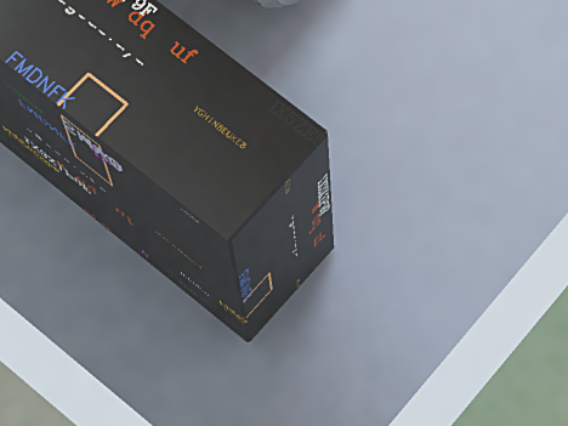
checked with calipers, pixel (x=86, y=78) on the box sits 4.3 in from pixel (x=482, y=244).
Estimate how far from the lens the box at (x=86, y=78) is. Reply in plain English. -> It's 16.6 in away.
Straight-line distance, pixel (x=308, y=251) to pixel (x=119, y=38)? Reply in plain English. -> It comes to 2.8 in.
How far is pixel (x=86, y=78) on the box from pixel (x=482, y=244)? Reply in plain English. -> 4.3 in
